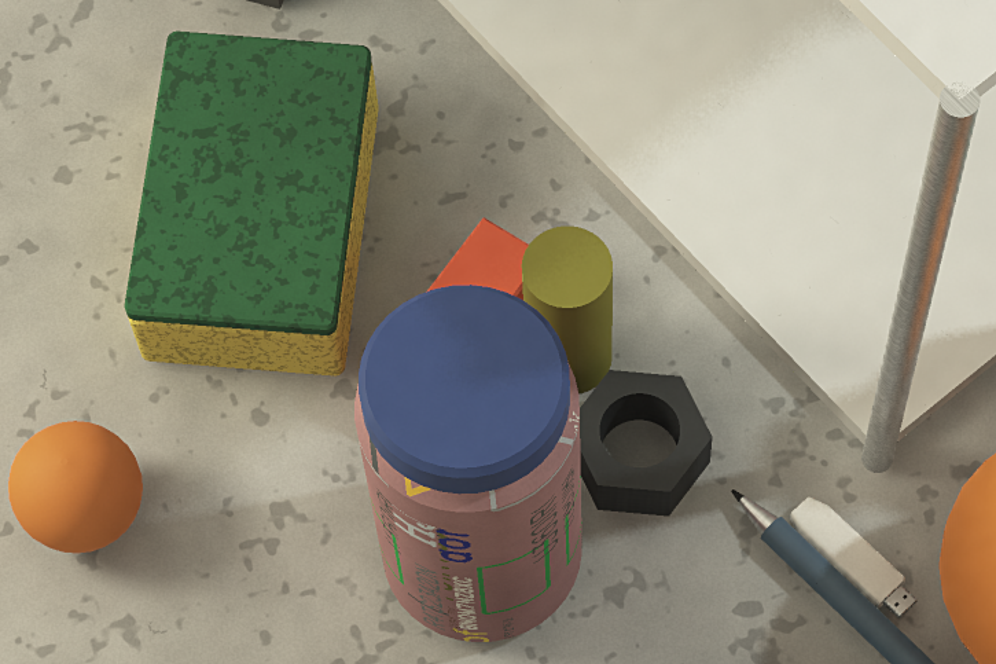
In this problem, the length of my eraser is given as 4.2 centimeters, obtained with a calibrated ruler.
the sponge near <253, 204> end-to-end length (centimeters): 10
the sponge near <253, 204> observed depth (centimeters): 89
